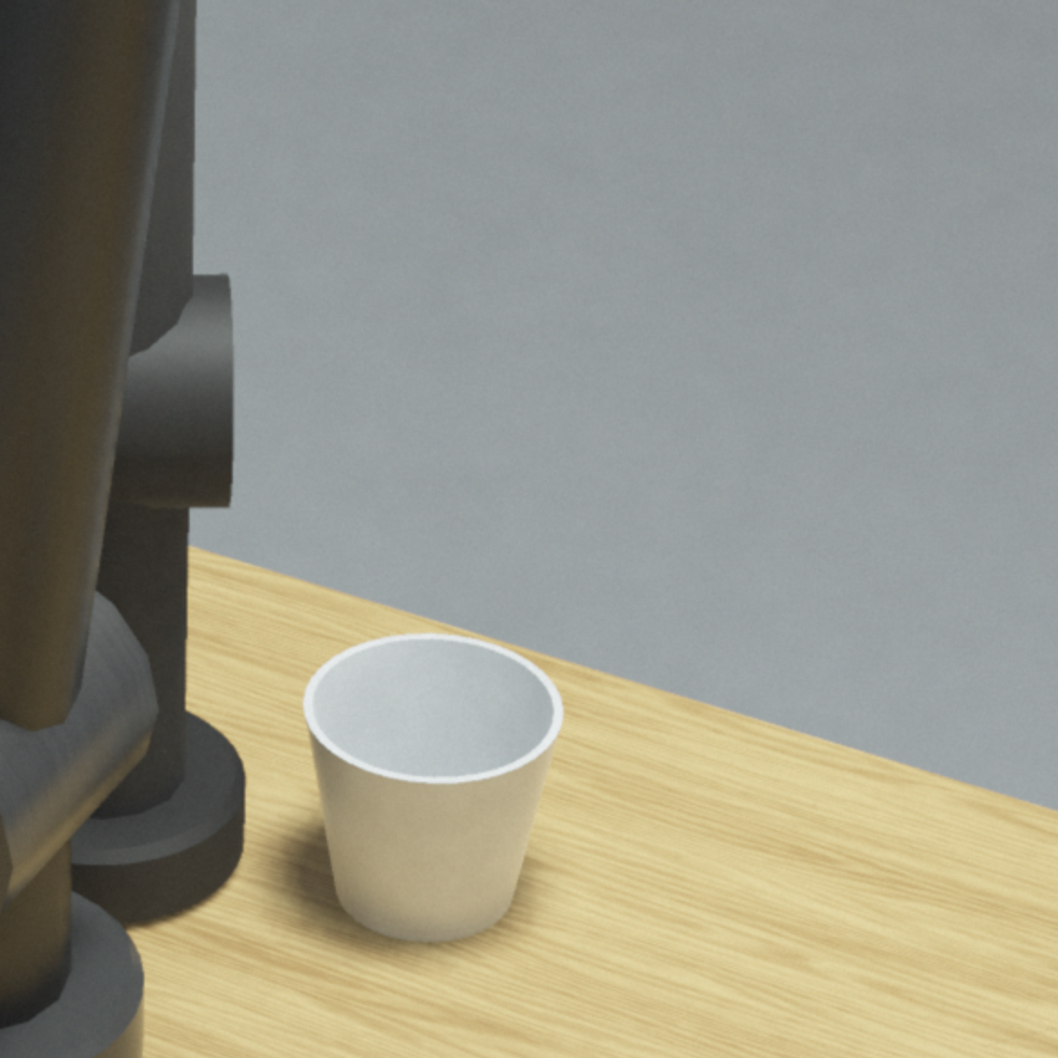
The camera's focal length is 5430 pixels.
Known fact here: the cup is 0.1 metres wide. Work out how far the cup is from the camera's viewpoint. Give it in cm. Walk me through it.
Real size = 10.0 cm (your figure)
Edge pixels: (323, 805), (548, 766)
Size in the image = √((548 − 323)² + (805 − 766)²) = 228 px
Depth = focal length × real size / size in the image = 5430 × 10.0 / 228 = 238.2 cm
